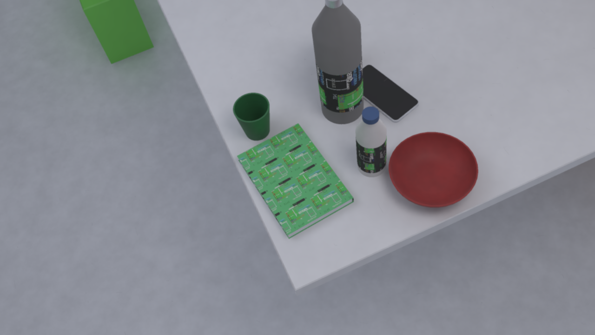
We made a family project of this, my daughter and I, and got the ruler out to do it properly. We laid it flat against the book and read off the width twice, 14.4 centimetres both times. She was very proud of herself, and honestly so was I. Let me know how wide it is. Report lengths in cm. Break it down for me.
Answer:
True size = 14.4 cm (given)
No estimate is needed, so the answer is 14.4 cm.
